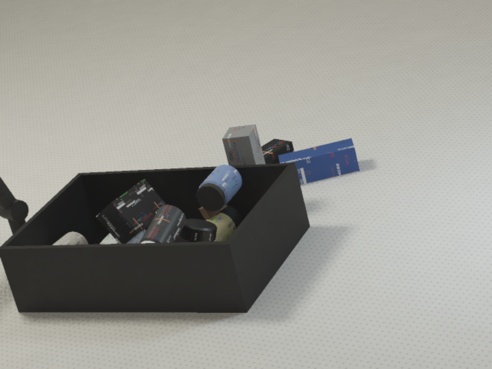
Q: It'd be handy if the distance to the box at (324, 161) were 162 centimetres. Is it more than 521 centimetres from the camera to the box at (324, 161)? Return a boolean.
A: false
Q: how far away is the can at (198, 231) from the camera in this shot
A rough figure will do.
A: about 337 centimetres
